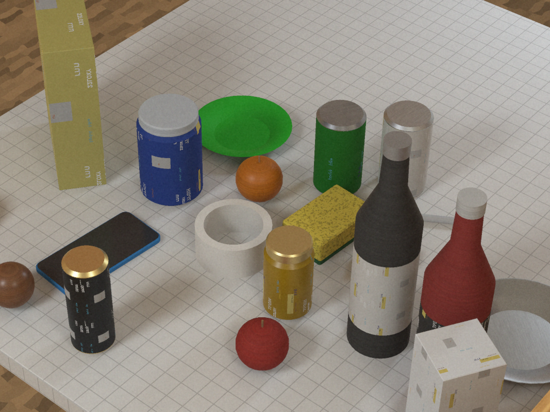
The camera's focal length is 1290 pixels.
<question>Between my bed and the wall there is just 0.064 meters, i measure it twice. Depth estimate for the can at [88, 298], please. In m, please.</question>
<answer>1.47 meters</answer>
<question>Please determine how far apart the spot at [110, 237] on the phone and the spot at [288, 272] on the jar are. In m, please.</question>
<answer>0.28 meters</answer>
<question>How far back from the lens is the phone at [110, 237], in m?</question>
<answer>1.67 meters</answer>
